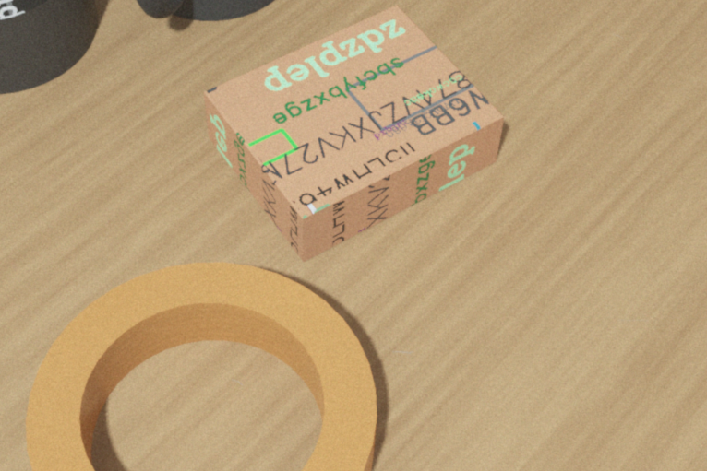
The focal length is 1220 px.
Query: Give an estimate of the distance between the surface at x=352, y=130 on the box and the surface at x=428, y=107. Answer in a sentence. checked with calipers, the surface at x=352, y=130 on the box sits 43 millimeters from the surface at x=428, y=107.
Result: Between the surface at x=352, y=130 on the box and the surface at x=428, y=107, the distance is 43 millimeters.
